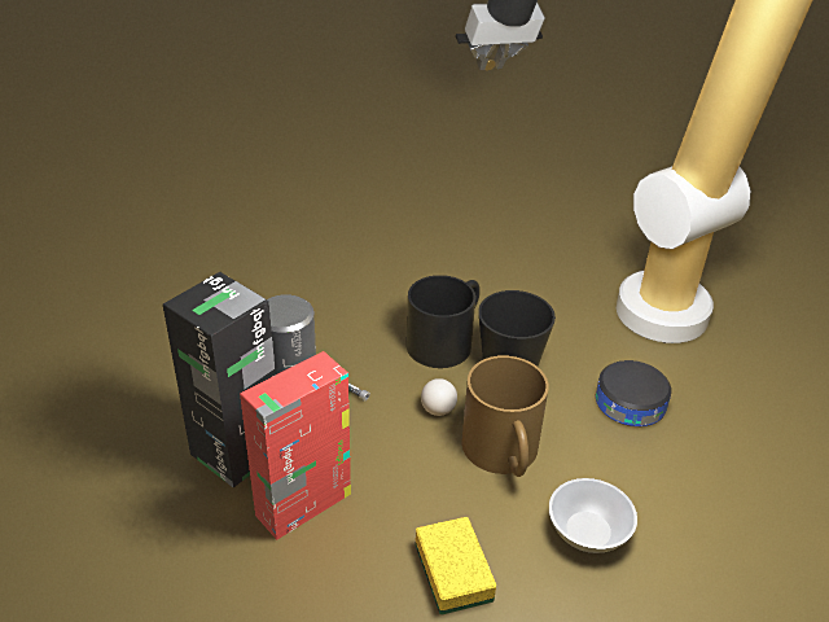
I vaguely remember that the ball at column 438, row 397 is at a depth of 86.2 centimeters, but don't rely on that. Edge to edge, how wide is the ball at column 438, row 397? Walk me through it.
Distance ≈ 103.7 cm
Endpoints: (421, 397), (456, 397)
Span in pixels = 456 - 421 = 35 px
Focal length ≈ 900 px
Physical span = distance · span in pixels / focal length = 103.7 · 35 / 900 = 4.0 cm
